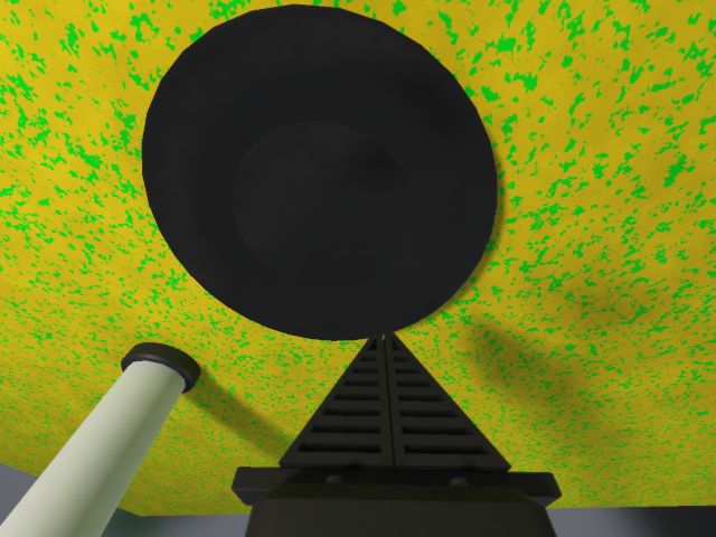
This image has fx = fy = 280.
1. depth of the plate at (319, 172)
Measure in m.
I'd say 0.205 m.
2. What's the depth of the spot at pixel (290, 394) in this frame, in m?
About 0.403 m from the camera.
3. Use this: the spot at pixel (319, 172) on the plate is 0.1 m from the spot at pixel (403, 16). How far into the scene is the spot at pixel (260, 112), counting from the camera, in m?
0.177 m.
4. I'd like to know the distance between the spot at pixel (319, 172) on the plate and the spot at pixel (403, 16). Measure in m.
Straight line: 0.1 m.
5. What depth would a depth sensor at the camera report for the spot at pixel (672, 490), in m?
It's 0.535 m away.
